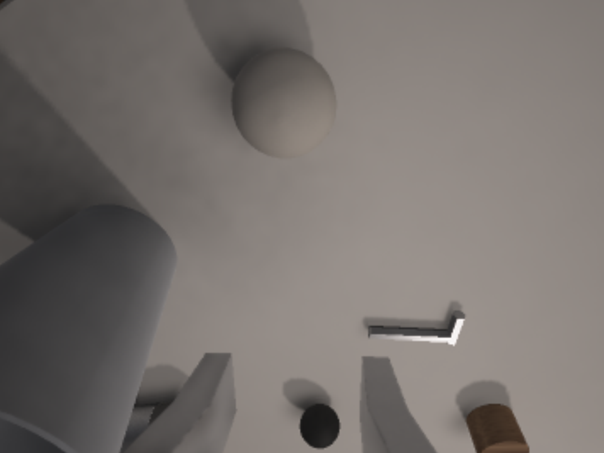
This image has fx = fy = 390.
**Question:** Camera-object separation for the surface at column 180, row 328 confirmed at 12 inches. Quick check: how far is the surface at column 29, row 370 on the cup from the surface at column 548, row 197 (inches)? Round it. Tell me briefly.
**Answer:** 11 inches

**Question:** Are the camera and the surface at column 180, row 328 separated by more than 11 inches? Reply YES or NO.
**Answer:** YES

